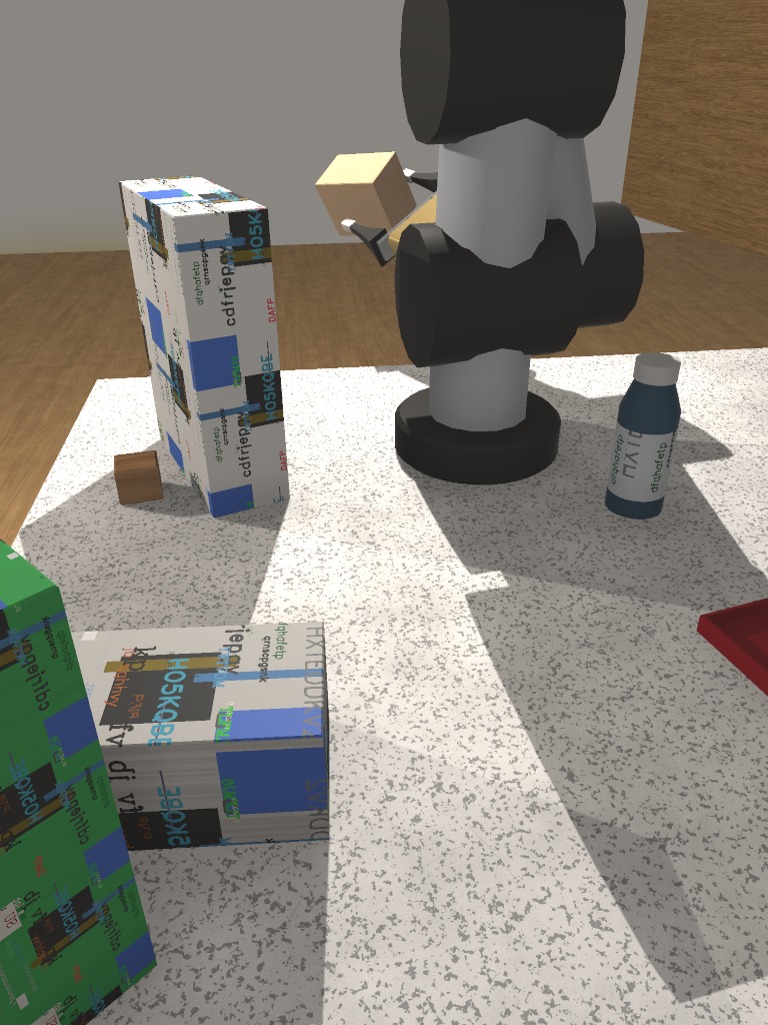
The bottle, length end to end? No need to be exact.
Estimated 0.12 m.
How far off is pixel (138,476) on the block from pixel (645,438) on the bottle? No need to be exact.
About 0.37 m apart.
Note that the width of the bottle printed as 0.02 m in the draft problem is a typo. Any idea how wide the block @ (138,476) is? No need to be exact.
I'd put it at 0.03 m.
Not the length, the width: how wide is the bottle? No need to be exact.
Close to 0.04 m.
